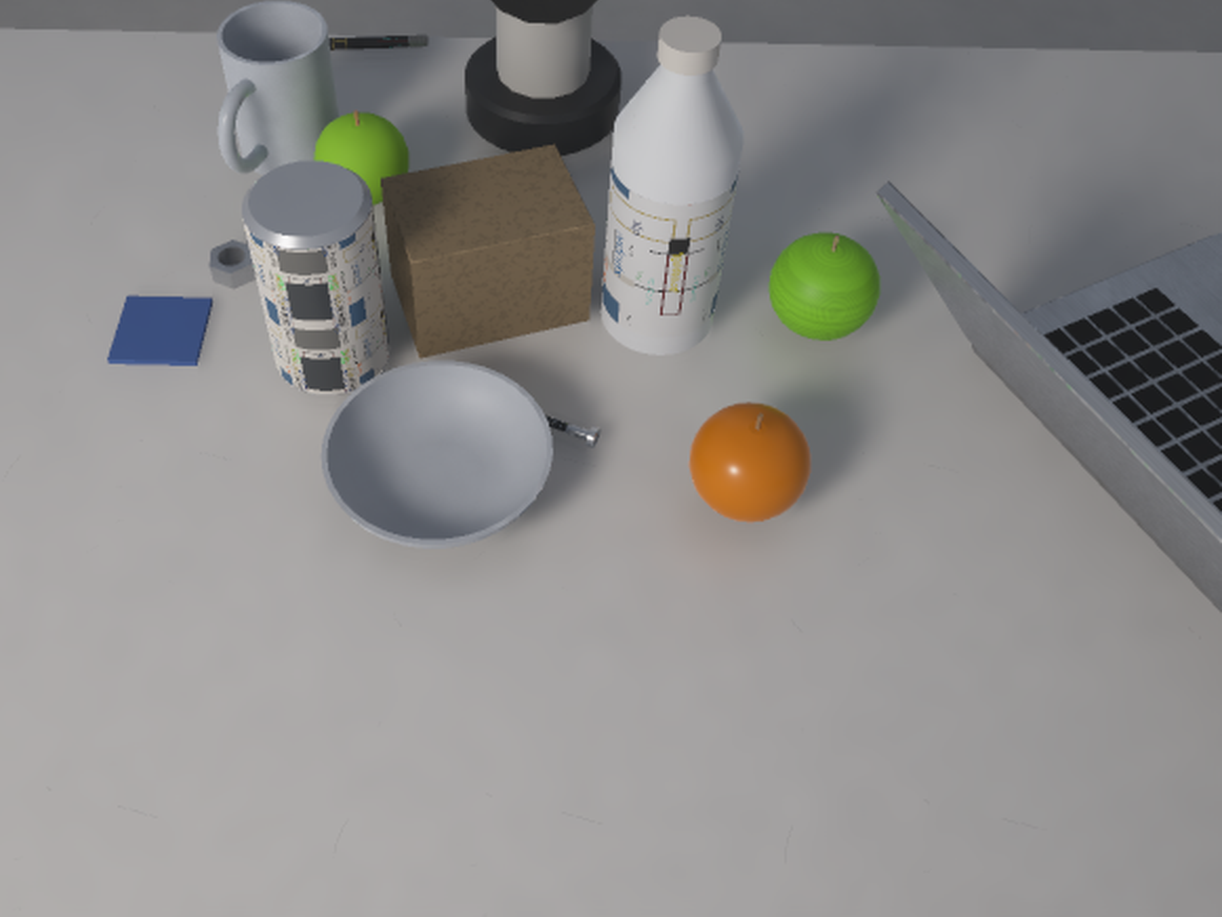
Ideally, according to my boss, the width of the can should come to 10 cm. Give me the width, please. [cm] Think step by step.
Distance from the camera ≈ 66.7 cm
Opposite edges: (259, 285), (378, 270)
Size in pixels = √((378 - 259)² + (285 - 270)²) = 120 px
Focal length ≈ 1280 px
Actual size = distance from the camera × size in pixels / focal length = 66.7 × 120 / 1280 = 6.3 cm
